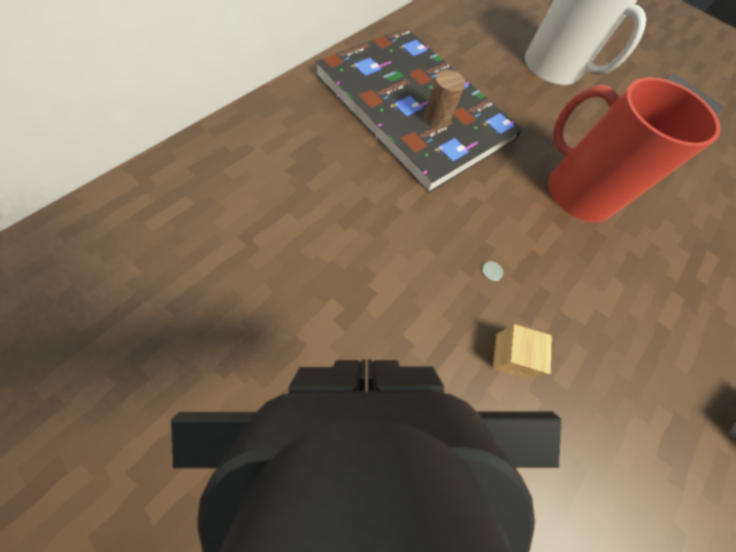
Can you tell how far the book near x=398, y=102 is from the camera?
388mm

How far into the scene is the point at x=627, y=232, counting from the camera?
370mm

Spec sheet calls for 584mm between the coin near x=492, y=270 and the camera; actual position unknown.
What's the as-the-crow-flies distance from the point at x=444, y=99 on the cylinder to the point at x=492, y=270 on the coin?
185mm

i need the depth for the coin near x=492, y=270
328mm

